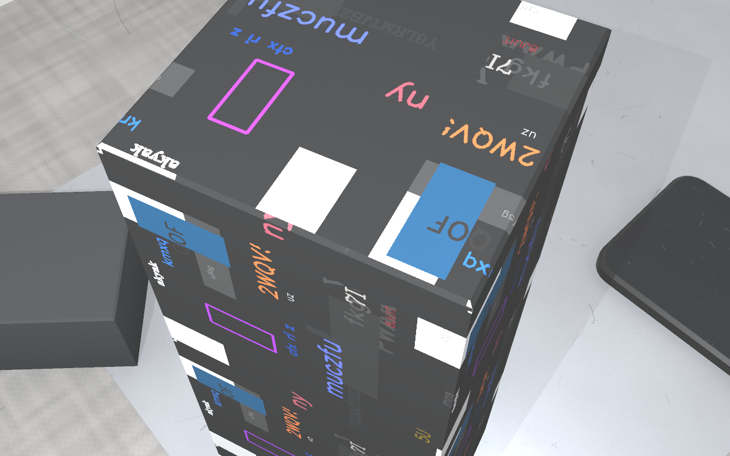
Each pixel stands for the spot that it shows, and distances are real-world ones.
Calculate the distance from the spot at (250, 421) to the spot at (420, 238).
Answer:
4.2 in.
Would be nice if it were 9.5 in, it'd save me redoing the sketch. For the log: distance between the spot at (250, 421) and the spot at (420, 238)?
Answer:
4.2 in.
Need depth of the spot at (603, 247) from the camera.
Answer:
13.9 in.
